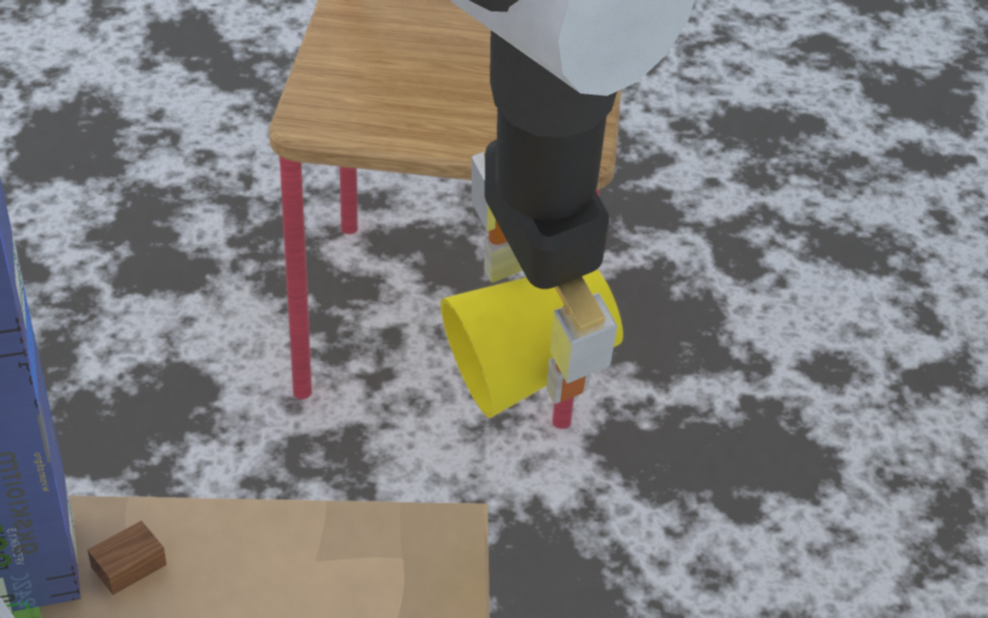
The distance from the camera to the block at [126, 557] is 31 inches.
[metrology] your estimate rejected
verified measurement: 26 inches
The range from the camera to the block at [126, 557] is 26 inches.
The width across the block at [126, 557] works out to 1 inch.
